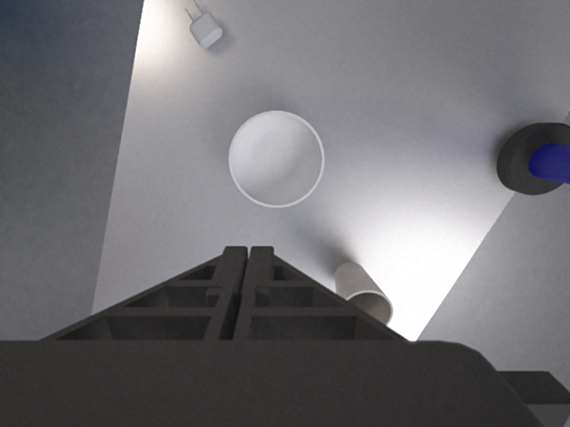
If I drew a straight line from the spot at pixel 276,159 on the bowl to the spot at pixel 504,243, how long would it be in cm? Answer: 140.1
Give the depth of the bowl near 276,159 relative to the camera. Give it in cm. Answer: 36
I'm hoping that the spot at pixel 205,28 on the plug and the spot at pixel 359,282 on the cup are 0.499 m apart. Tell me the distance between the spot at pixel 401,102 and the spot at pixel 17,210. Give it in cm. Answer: 161.9
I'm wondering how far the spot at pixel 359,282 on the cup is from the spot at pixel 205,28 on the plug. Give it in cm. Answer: 34.1
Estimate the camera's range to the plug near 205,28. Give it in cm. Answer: 29.9
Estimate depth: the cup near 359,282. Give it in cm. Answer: 34.7
